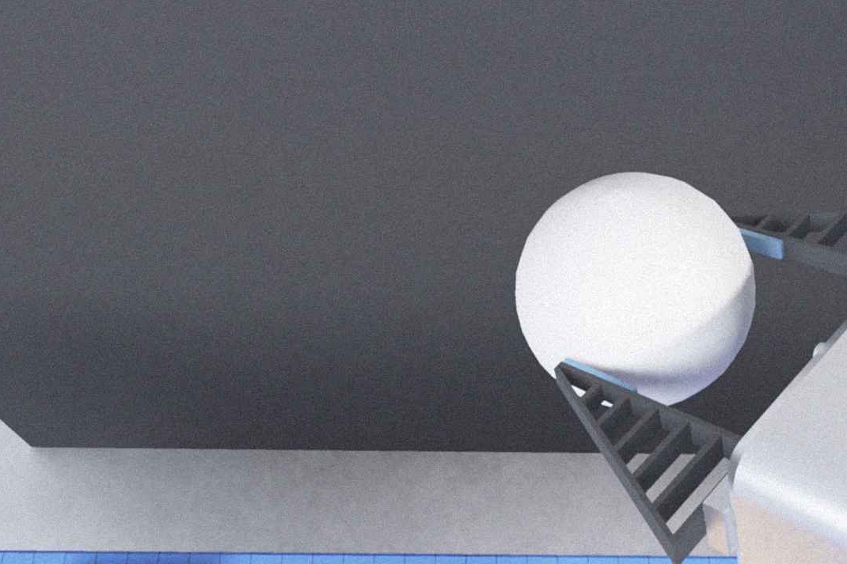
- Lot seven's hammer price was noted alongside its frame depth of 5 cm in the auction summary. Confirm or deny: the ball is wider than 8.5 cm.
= No.
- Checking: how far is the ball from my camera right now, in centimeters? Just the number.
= 26
